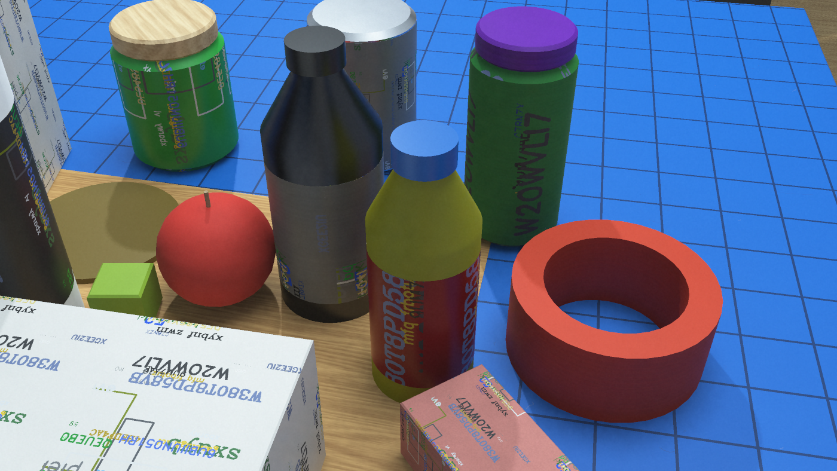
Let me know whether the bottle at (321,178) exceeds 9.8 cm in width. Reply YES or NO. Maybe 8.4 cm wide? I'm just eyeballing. NO
